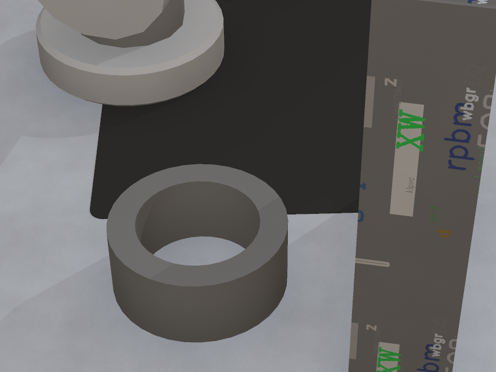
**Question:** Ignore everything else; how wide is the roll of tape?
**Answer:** 10.6 cm.

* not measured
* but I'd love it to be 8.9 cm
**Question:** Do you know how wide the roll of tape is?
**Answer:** 10.6 cm.

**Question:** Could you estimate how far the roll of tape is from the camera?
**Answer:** 70 cm.

